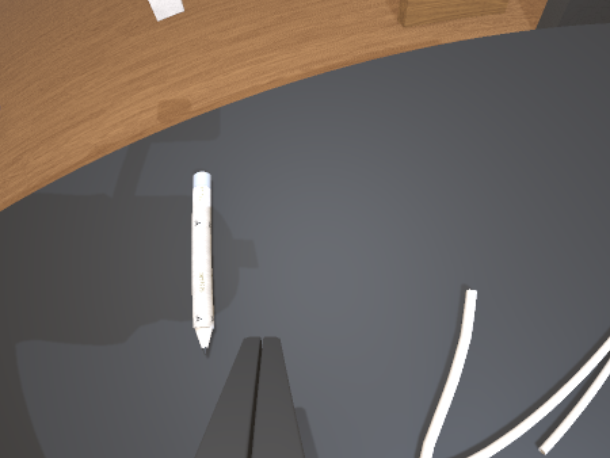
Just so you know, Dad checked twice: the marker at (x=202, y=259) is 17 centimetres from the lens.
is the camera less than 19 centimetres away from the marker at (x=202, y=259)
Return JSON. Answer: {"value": true}
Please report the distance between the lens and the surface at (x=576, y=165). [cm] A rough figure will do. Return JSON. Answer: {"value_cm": 19}
